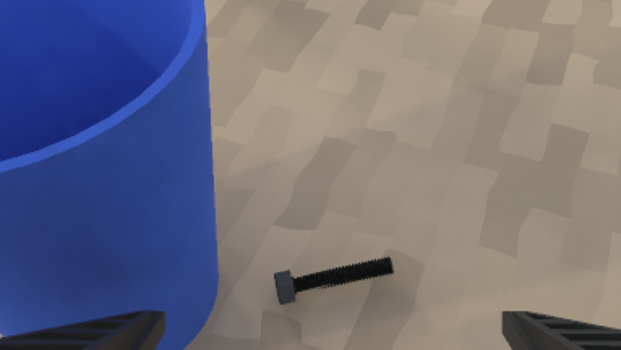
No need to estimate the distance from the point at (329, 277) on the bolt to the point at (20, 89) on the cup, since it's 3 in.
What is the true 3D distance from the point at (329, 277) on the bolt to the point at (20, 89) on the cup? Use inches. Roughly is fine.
3
